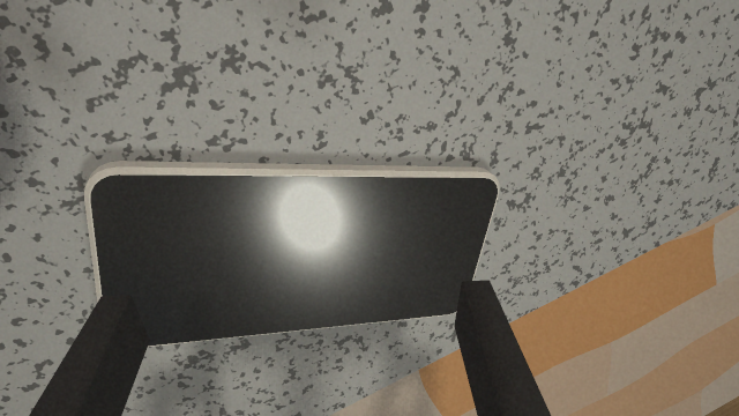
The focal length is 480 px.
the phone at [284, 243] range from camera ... 18 centimeters
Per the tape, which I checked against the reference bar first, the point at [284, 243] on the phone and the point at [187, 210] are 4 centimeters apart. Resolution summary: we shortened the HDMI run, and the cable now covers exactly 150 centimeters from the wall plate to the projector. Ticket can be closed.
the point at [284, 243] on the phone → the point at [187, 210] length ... 4 centimeters
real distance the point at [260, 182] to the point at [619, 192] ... 19 centimeters
